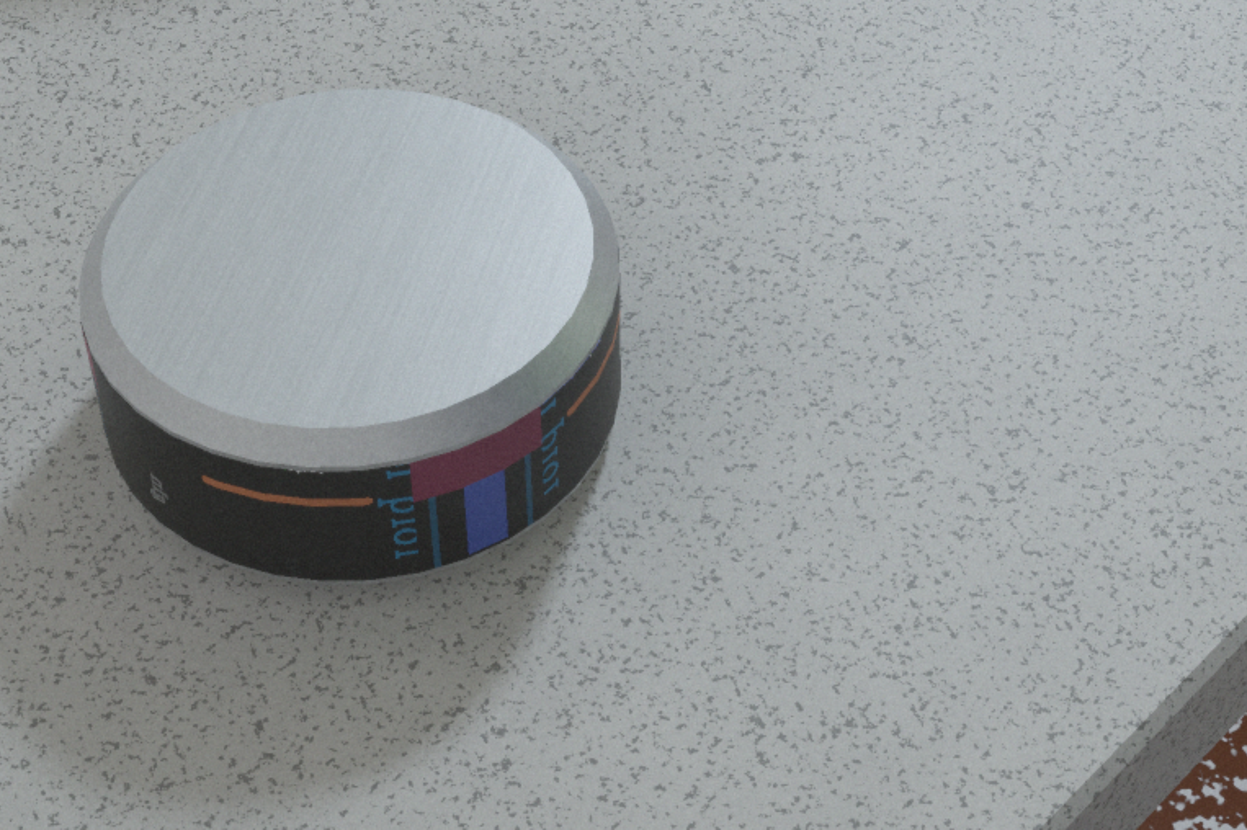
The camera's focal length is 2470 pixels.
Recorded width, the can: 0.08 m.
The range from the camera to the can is 0.36 m.
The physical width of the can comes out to 0.08 m.
